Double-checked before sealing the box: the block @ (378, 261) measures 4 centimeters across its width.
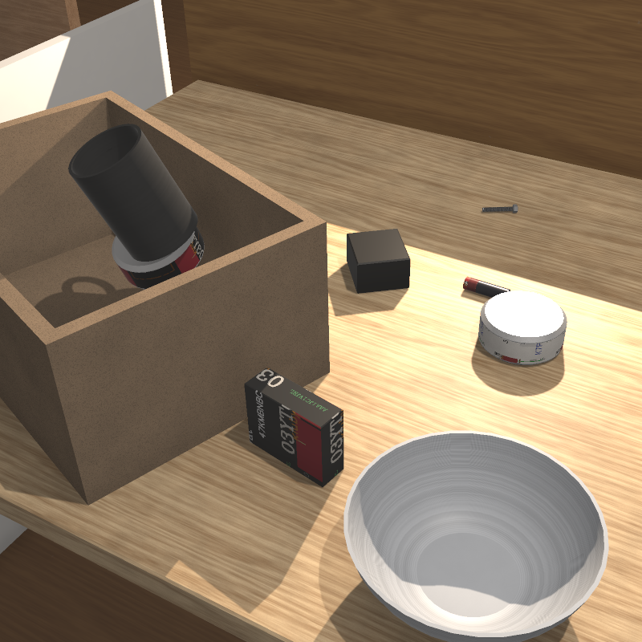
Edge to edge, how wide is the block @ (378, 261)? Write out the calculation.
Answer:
Real span = 4.0 cm (as stated)
No estimate is needed, so the answer is 4.0 cm.
